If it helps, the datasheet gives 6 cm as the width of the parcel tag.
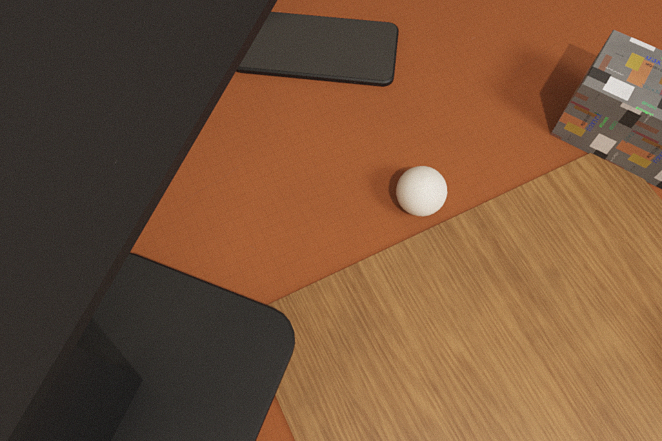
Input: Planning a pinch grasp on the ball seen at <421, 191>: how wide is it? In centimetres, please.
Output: 3.8
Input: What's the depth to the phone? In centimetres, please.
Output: 52.8
